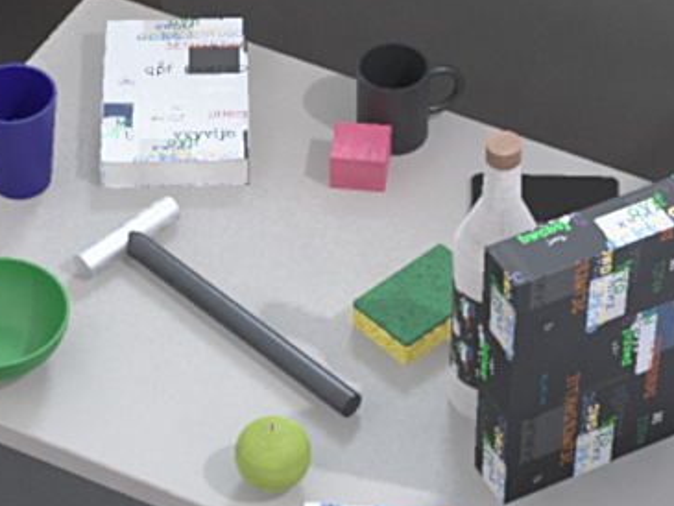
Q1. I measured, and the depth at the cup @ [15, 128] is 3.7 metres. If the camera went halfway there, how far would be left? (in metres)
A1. 1.85 metres

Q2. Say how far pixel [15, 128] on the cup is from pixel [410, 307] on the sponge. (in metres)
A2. 0.55 metres

